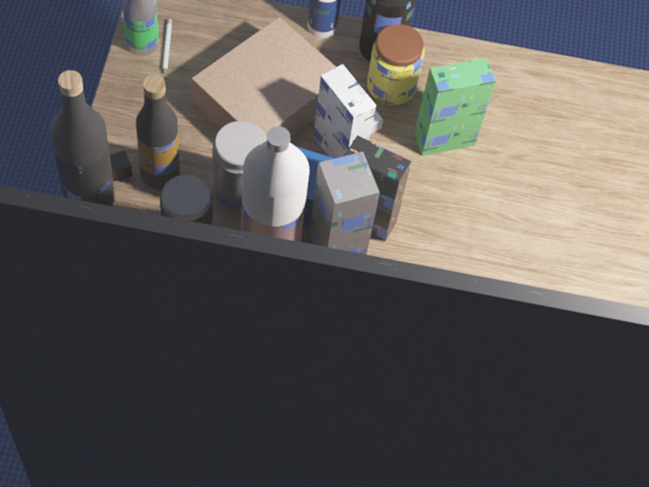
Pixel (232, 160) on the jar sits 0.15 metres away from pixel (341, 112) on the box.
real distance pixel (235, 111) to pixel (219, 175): 0.11 metres
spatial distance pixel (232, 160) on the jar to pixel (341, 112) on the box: 0.15 metres
